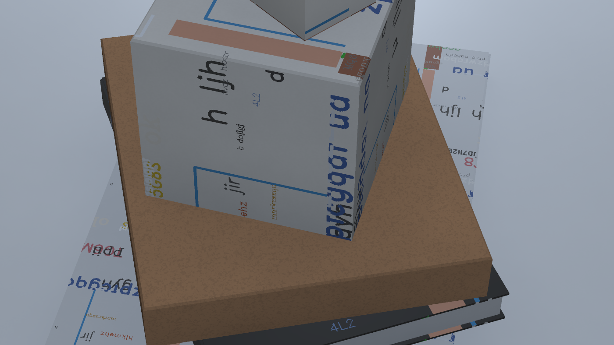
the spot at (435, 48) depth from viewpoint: 65.8 centimetres.
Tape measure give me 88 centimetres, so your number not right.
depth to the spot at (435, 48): 88 centimetres.
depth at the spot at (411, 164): 73.4 centimetres.
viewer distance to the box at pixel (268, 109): 64.7 centimetres.
